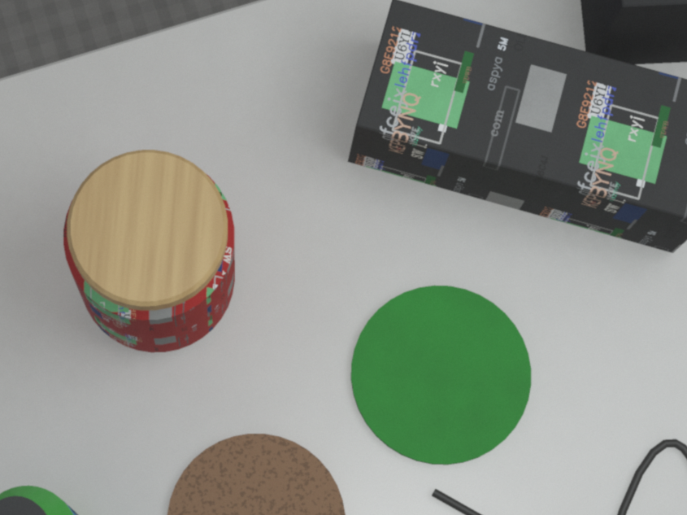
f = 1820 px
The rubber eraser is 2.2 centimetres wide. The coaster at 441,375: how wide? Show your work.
Depth ≈ 98.6 cm
Endpoints: (351, 375), (531, 375)
Apparent size = 531 - 351 = 180 px
Real size = depth * apparent size / focal length = 98.6 * 180 / 1820 = 9.8 cm
